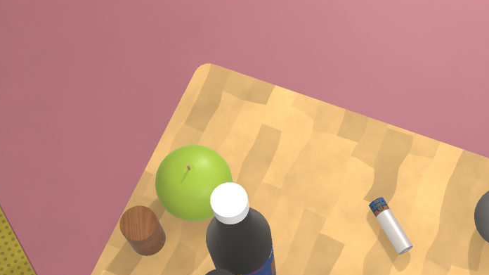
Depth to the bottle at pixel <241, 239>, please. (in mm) 638
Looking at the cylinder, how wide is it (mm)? 38
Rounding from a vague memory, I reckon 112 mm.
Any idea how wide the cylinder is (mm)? 38
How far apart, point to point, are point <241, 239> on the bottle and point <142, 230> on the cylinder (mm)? 174
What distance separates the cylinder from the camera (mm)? 769
